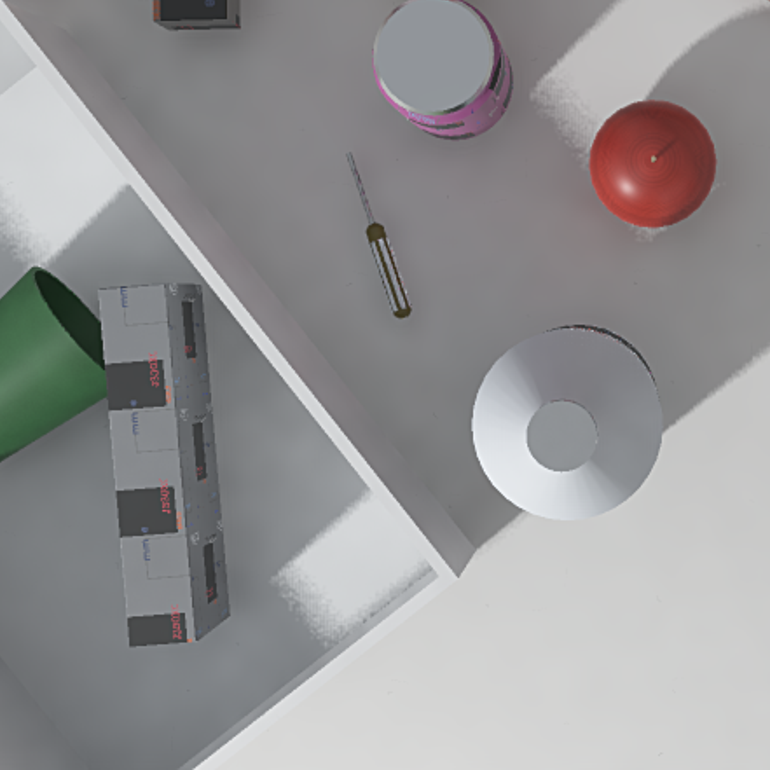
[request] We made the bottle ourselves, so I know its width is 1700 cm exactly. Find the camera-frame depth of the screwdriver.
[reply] 115.5 cm
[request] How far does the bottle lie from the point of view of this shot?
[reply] 85.7 cm
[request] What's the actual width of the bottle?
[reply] That 1700 cm doesn't fit this picture. I'd estimate 8.7 cm.
